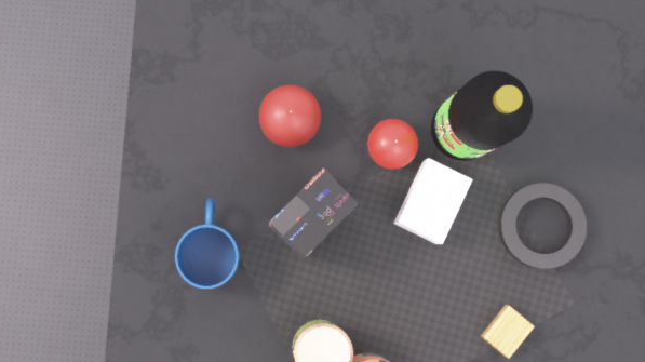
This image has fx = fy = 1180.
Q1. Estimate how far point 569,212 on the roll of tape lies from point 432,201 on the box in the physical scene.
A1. That's roughly 0.19 m.

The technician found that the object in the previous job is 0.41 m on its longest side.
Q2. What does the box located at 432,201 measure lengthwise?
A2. It's about 0.1 m long.

